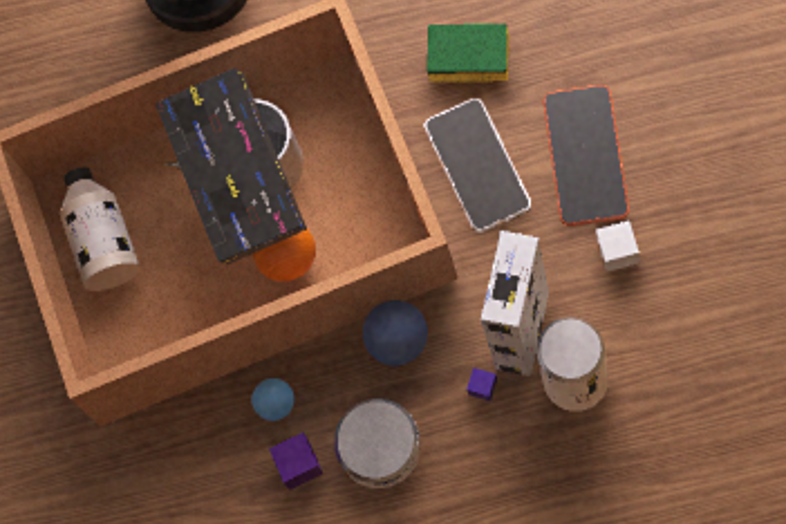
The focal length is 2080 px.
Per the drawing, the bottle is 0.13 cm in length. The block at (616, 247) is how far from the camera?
2.12 metres
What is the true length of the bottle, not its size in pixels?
That 0.13 cm doesn't fit this picture. I'd estimate 0.13 metres.
